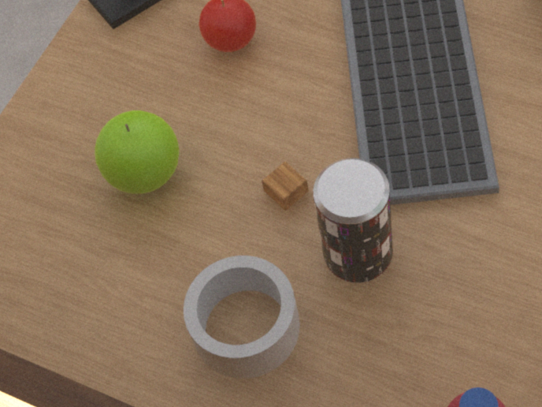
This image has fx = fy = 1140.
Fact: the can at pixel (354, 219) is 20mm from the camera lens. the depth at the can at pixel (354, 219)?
I think there's been a mix-up: it looks like 966mm, not 20mm.
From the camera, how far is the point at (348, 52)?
1190mm
